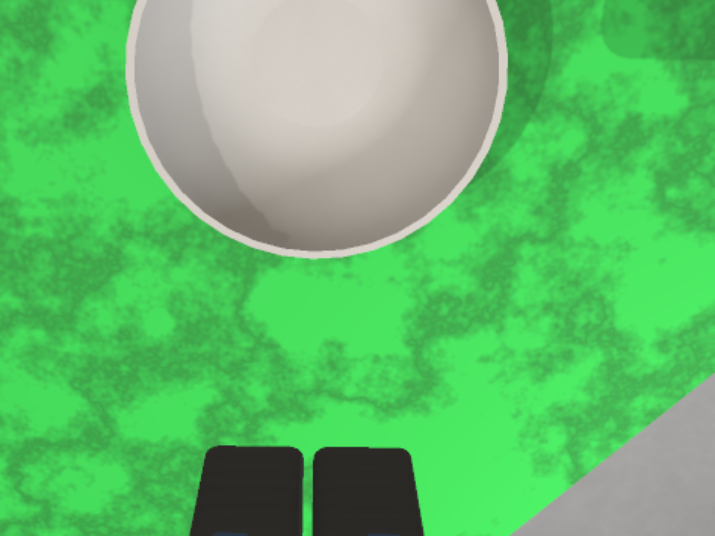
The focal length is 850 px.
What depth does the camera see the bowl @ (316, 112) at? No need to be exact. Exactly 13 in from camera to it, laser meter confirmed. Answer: 13 in.
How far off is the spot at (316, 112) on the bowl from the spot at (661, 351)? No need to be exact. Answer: 7 in.
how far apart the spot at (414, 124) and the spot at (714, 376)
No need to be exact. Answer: 50 in.
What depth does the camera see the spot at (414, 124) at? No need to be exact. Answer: 13 in.
